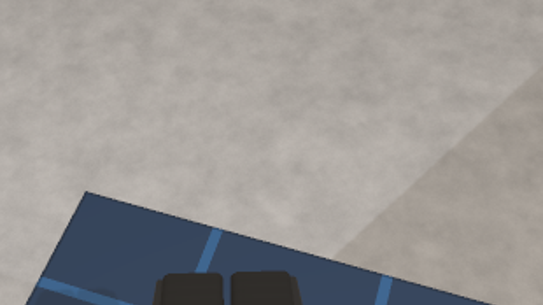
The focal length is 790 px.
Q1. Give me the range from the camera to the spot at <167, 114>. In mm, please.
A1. 1515

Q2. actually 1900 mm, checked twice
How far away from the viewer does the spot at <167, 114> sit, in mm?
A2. 1900

